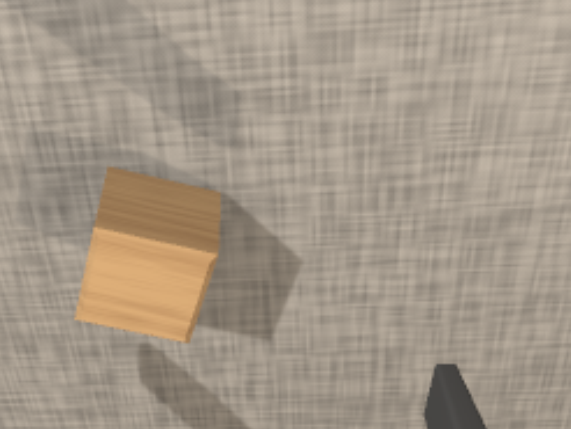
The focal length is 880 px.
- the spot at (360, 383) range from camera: 25 centimeters.
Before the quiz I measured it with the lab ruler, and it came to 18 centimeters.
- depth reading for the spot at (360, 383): 18 centimeters.
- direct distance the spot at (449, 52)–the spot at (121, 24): 5 centimeters.
